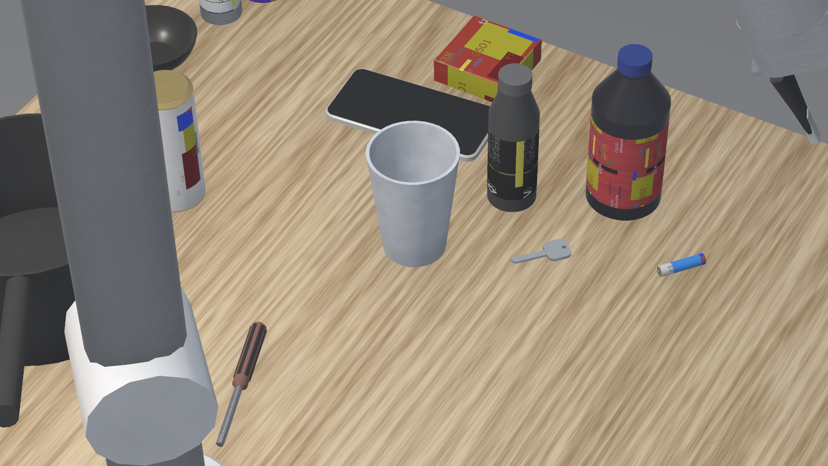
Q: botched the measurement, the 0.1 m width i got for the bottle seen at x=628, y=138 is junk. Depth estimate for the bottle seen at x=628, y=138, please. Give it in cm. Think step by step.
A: Physical size ~ 6.9 cm
Endpoints: (590, 128), (667, 136)
Size in pixels = sqrt((667 - 590)**2 + (136 - 128)**2) = 77 px
Focal length ~ 1960 px
Distance from the camera = focal length * physical size / size in pixels = 1960 * 6.9 / 77 = 175.6 cm
